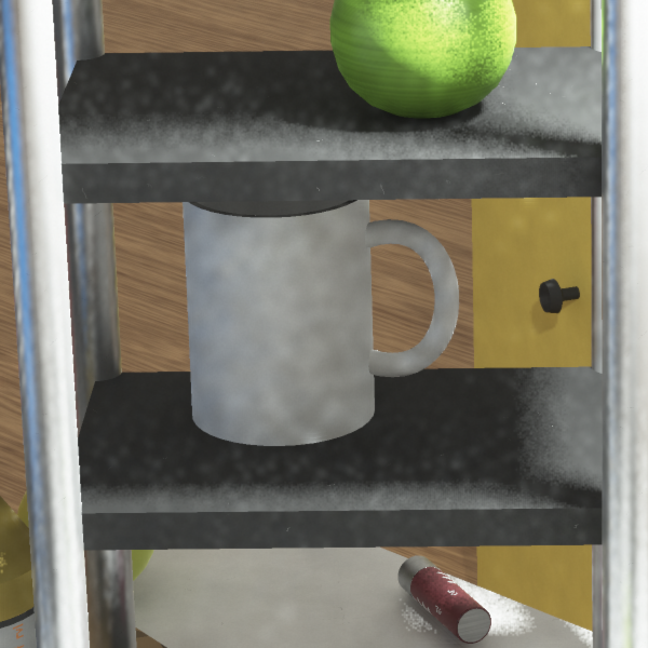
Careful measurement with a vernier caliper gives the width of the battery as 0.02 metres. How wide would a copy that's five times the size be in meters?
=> 0.1
